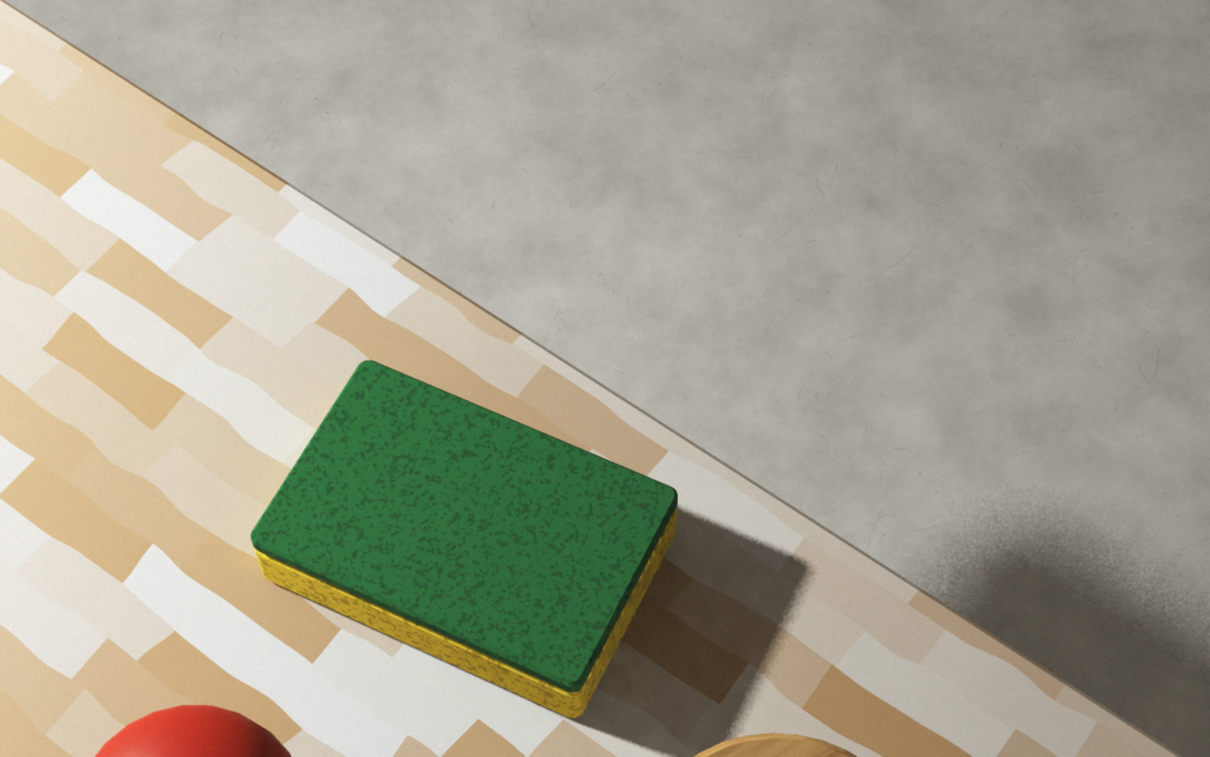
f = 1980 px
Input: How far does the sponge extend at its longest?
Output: 0.109 m end to end.
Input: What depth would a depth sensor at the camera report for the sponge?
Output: That's 0.571 m.
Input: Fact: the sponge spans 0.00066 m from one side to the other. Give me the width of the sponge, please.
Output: It looks closer to 0.073 m, so I'd double-check that 0.00066 m.
